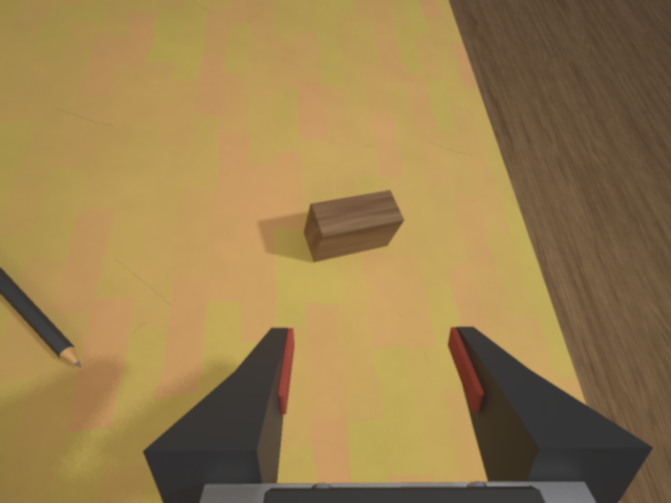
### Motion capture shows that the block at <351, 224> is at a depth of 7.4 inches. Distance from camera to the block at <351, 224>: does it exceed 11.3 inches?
no

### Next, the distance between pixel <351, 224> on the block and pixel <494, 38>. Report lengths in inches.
~69.8 inches

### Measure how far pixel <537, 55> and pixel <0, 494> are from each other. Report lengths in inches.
~77.2 inches

